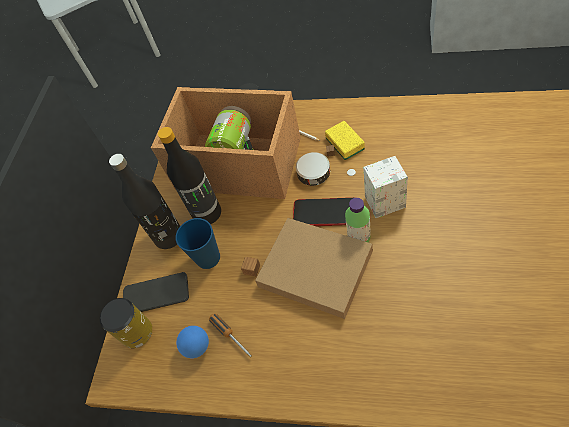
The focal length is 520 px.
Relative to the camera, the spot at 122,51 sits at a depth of 294.5 cm.
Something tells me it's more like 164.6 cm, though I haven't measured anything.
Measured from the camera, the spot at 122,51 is 294.5 cm away.
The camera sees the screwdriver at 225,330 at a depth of 110.1 cm.
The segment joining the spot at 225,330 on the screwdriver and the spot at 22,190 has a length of 70.7 cm.
